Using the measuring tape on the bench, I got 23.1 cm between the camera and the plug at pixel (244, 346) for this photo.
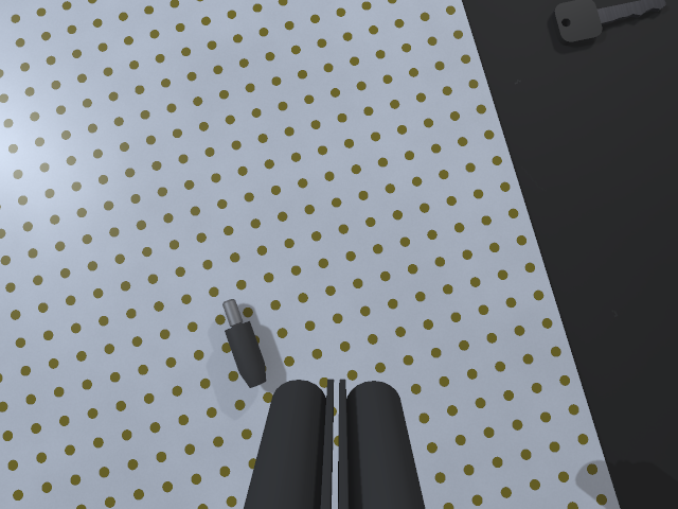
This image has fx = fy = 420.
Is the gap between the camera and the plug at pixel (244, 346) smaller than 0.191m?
nope

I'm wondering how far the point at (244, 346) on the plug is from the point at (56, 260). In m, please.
0.127m

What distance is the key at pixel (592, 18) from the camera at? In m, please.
0.26m

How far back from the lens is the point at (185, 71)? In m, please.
0.263m

